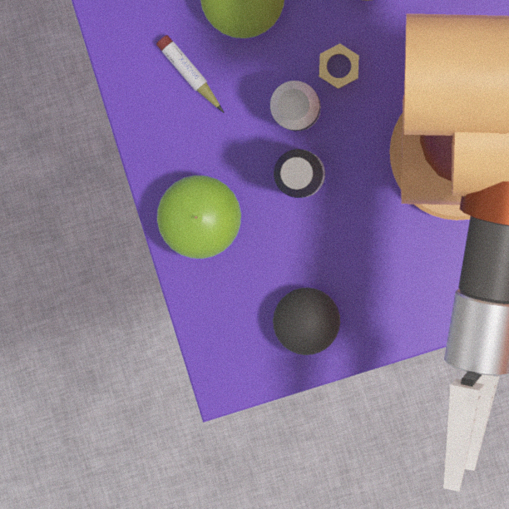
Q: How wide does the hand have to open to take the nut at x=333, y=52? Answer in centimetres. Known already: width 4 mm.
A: That 4 mm doesn't fit this picture. I'd estimate 4 centimetres.
